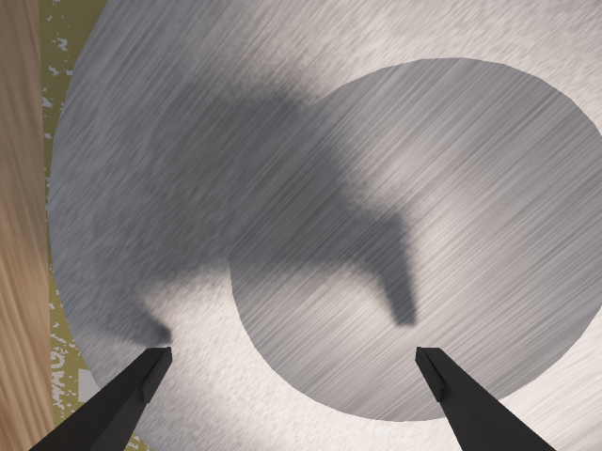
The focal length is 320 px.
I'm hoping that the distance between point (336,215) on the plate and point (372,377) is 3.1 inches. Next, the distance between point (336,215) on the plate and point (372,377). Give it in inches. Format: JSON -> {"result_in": 3}
